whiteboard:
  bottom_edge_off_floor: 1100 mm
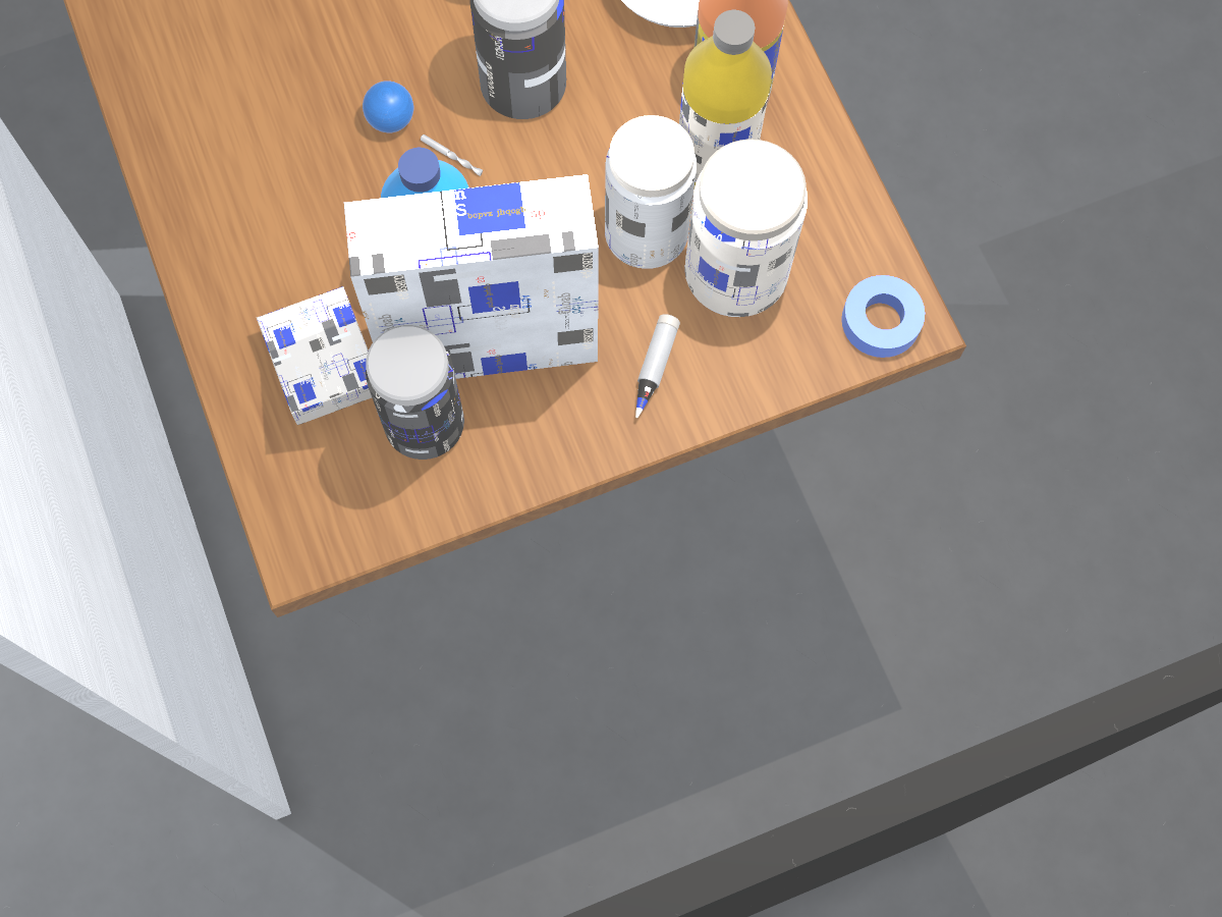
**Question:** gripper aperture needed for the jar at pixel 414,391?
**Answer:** 61 mm.

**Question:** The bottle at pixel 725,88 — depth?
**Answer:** 1198 mm.

